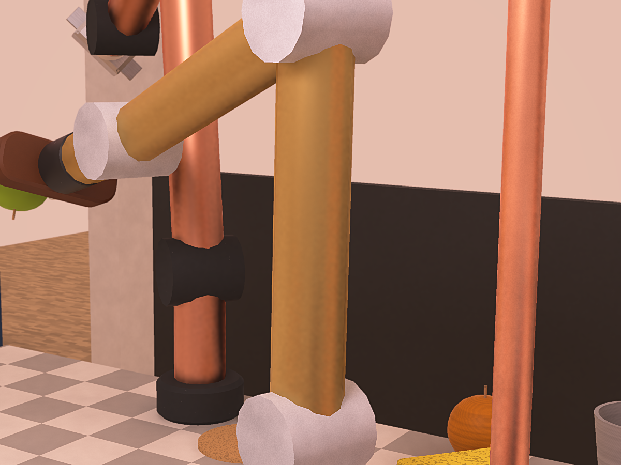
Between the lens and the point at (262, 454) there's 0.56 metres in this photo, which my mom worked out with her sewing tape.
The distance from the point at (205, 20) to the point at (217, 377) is 0.284 metres.
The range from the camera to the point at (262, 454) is 0.56 metres.
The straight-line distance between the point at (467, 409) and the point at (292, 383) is 0.221 metres.
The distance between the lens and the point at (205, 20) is 0.817 metres.
